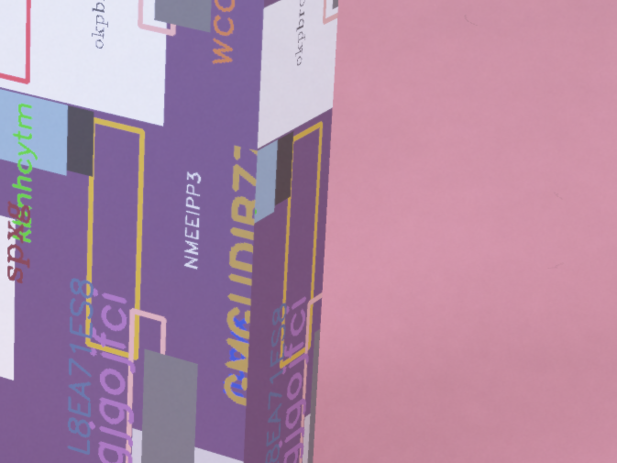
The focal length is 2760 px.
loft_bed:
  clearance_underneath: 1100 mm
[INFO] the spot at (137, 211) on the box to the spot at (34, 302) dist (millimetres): 45
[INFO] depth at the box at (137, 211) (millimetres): 696
